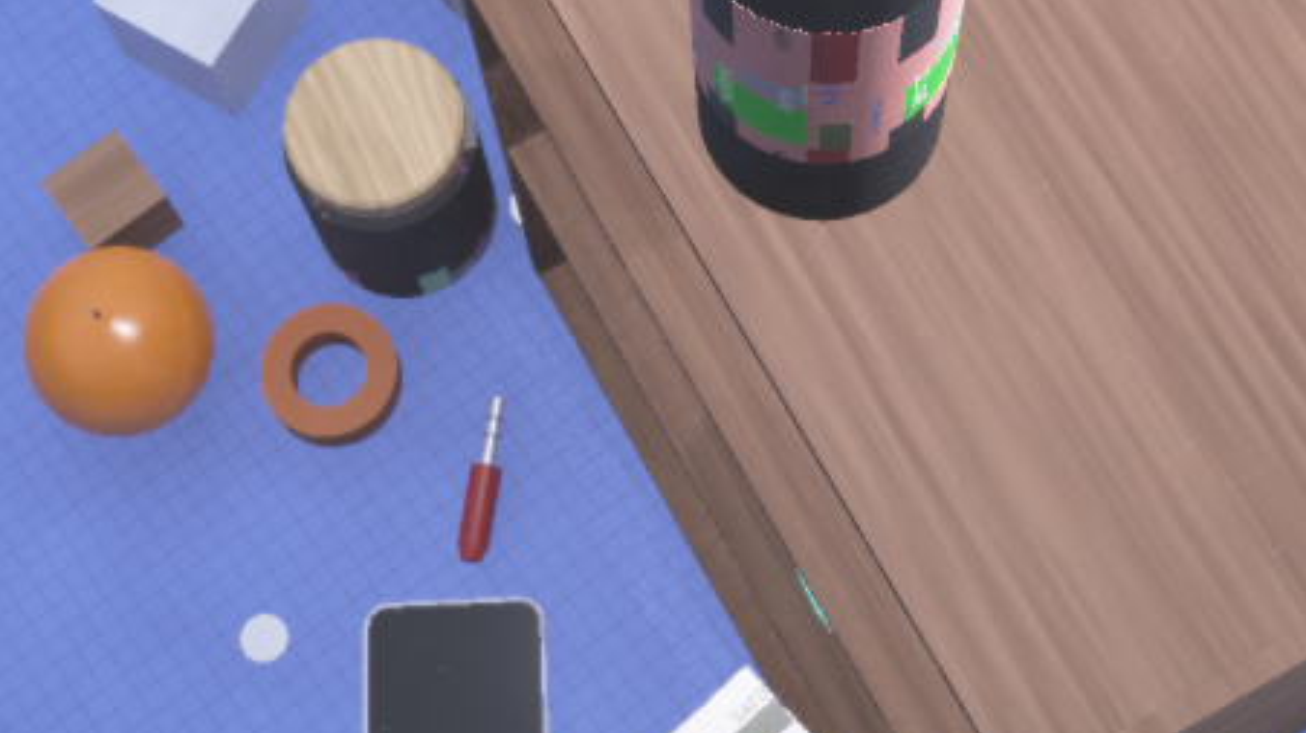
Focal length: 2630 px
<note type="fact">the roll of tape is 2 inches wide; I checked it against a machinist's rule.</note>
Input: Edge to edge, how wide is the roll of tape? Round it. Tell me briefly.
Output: It's 2 inches, as stated.
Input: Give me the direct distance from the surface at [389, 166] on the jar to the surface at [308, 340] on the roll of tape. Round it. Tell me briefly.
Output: I get 4 inches.
